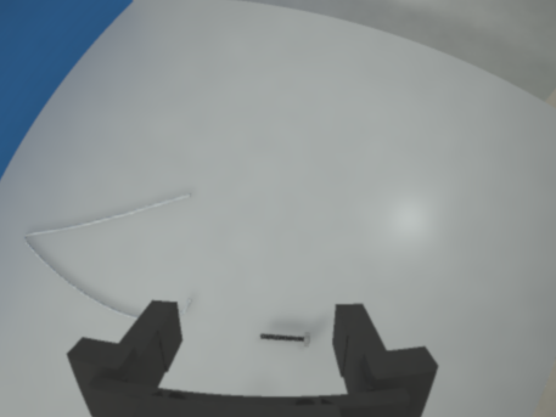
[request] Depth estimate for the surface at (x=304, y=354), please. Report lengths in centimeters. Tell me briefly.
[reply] Around 23 centimetres.
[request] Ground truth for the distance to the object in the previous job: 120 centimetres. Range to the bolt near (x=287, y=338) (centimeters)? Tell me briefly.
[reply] Close to 23 centimetres.
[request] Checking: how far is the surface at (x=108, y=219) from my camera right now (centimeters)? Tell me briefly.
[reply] Estimated at 29 centimetres.
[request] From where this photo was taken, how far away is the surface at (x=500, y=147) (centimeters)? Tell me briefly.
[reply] Approximately 26 centimetres.
